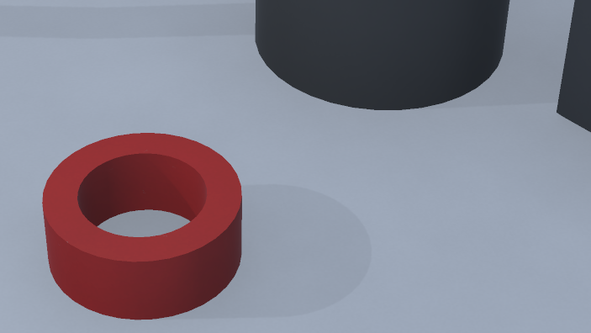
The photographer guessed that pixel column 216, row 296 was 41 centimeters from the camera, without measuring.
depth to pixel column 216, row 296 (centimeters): 36.1
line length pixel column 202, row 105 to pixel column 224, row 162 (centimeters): 5.4
